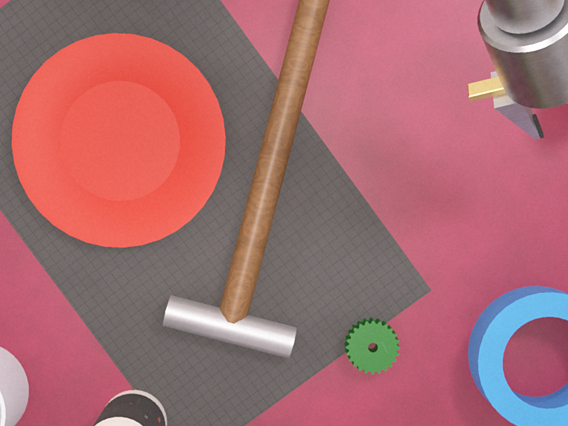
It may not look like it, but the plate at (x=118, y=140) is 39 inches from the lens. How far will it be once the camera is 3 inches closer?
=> 36 inches
